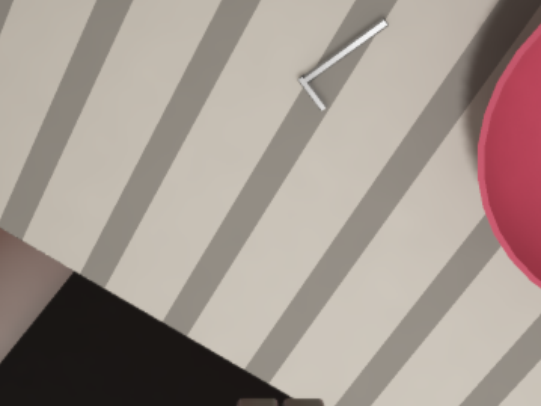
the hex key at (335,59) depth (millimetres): 417
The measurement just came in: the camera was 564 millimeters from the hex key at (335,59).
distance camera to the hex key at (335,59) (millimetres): 564
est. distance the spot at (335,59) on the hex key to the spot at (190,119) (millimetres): 117
